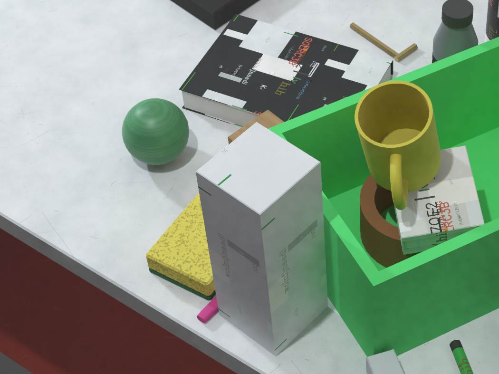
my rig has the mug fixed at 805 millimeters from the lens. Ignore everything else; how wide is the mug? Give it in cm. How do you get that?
Distance from the camera = 80.5 cm (from the question)
Opposite edges: (364, 154), (436, 133)
Apparent size = √((436 - 364)² + (154 - 133)²) = 75 px
Focal length ≈ 1250 px
Actual size = distance from the camera · apparent size / focal length = 80.5 · 75 / 1250 = 4.8 cm
